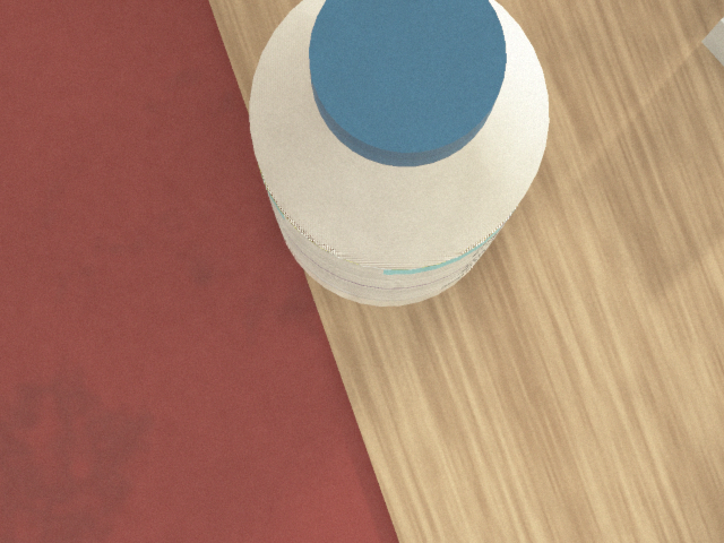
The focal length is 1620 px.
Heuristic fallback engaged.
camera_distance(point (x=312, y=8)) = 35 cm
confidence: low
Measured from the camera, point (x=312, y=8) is 28 cm away.
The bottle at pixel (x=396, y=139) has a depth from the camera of 24 cm.
